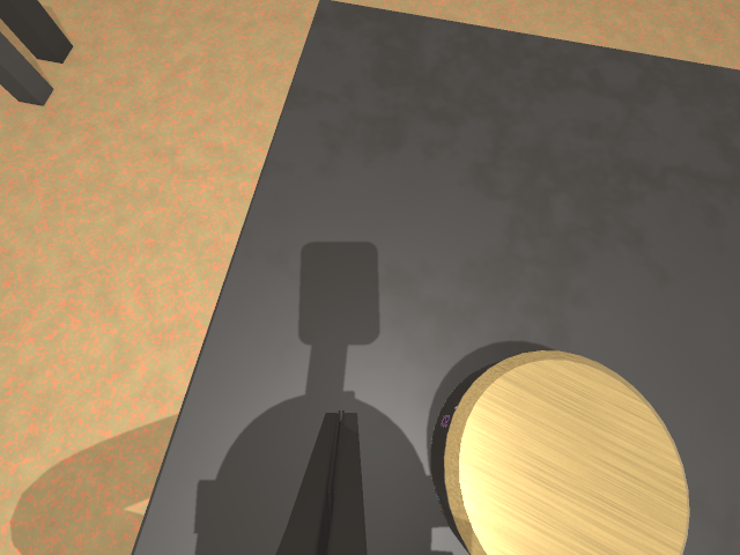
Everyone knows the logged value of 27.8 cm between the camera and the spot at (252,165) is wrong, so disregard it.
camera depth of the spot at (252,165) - 119.7 cm.
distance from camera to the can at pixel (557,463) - 13 cm.
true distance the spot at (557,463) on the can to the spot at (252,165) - 122.2 cm.
